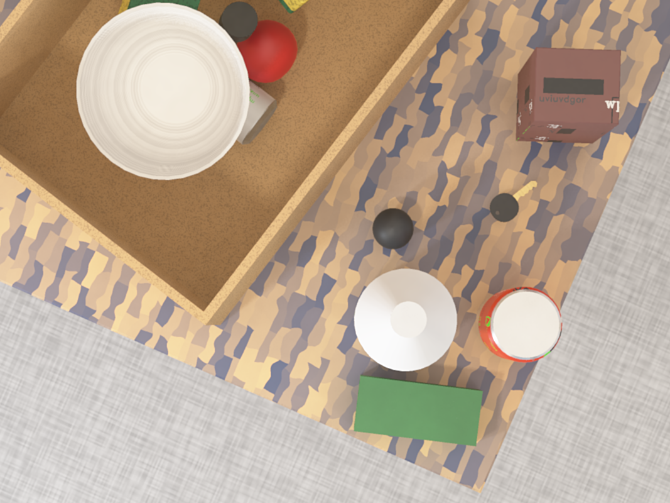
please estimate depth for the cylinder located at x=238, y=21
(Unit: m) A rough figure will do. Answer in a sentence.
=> In camera coordinates, the cylinder located at x=238, y=21 has a depth of 2 m.
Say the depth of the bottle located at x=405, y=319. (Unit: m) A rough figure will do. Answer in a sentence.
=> The bottle located at x=405, y=319 has a depth from the camera of 1.8 m.
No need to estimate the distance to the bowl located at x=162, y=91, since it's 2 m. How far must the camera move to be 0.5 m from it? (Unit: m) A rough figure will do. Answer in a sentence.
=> Going by the figure you gave, it's 1.5 m.
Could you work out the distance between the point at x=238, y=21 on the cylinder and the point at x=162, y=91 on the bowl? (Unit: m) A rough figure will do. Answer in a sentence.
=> The Euclidean distance from the point at x=238, y=21 on the cylinder to the point at x=162, y=91 on the bowl measures 0.1 m.
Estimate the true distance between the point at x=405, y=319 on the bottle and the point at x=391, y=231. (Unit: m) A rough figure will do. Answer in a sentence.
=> The Euclidean distance from the point at x=405, y=319 on the bottle to the point at x=391, y=231 measures 0.3 m.
